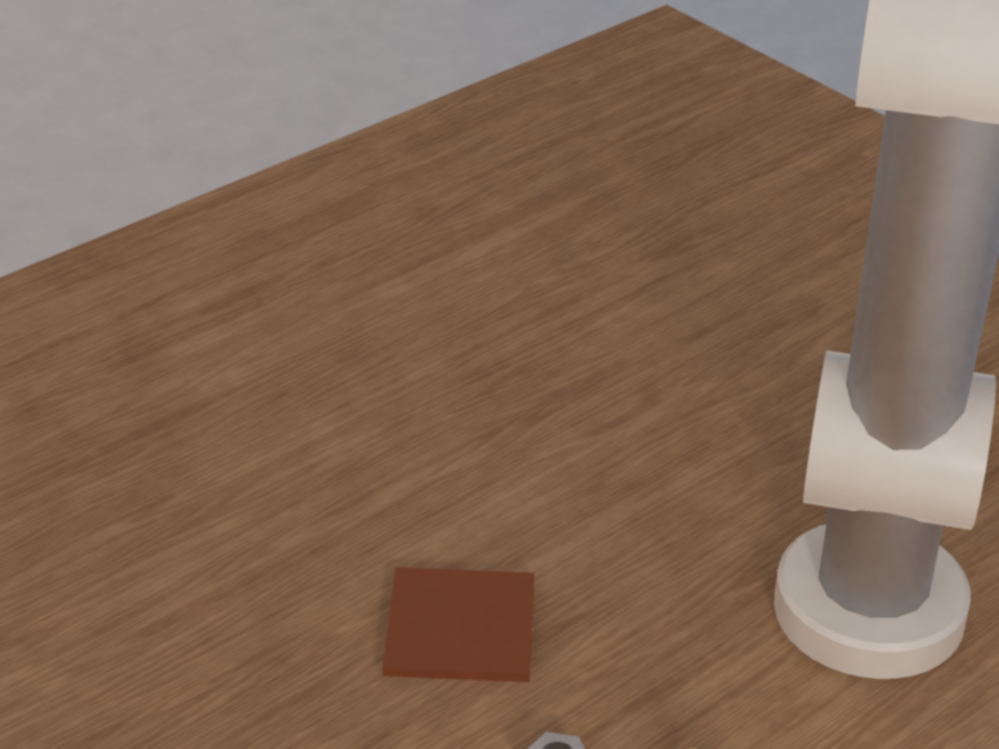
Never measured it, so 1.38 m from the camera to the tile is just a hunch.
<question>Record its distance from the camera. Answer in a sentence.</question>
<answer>Along the camera's viewing axis, the tile is 1.47 m out.</answer>
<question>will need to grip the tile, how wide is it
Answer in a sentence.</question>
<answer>The true width of the tile is 0.1 m.</answer>
